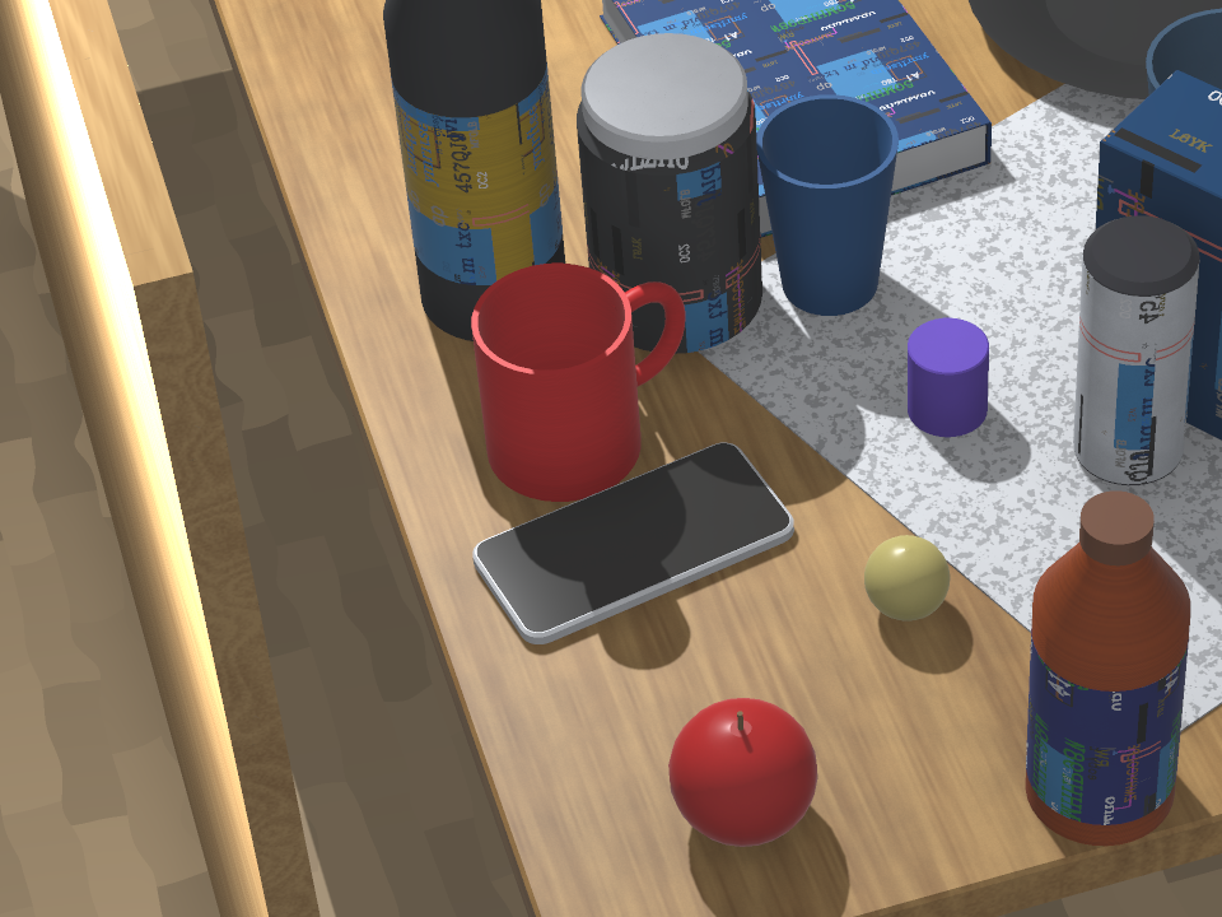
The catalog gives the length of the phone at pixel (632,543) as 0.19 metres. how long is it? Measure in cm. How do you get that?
Real size: about 19.0 cm, as given
There's nothing to calculate: the length is 19.0 cm.
